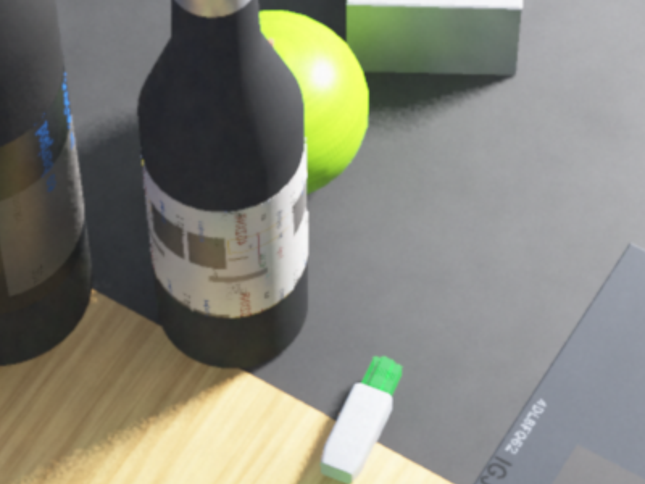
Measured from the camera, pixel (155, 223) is 113.4 cm away.
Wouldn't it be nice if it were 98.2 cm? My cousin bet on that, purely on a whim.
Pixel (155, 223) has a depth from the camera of 113.4 cm.
